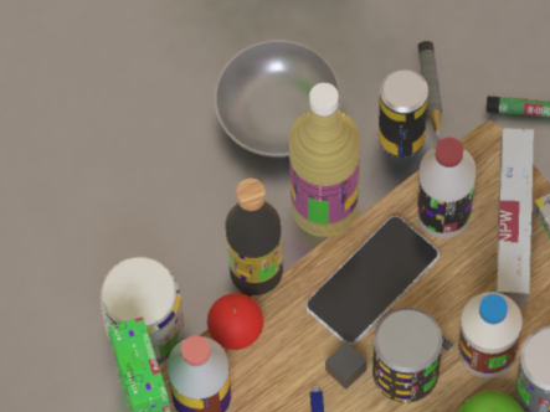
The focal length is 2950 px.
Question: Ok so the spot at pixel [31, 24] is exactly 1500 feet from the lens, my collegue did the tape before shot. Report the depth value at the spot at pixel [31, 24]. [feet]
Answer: It looks closer to 11.2 feet, so I'd double-check that 1500 feet.

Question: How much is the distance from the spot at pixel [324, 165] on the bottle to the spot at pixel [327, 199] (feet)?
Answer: 0.3 feet

